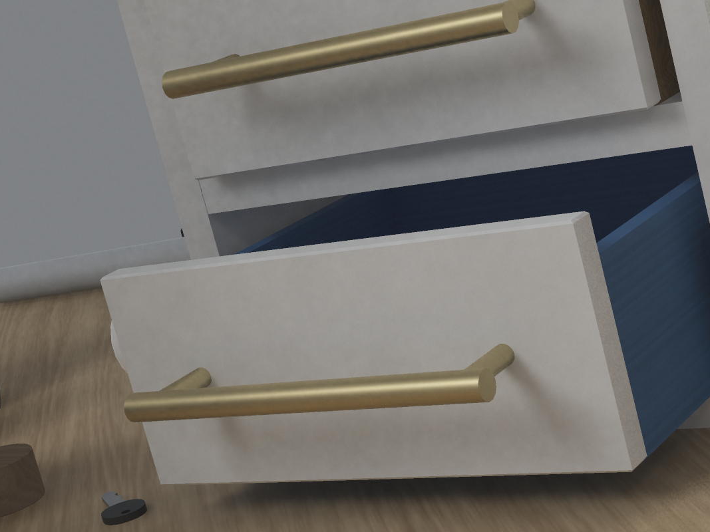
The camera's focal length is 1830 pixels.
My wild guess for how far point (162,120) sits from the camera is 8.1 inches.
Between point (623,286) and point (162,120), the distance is 9.6 inches.
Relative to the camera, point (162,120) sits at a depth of 30.4 inches.
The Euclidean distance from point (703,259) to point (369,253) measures 5 inches.
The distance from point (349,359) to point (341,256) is 1.5 inches.
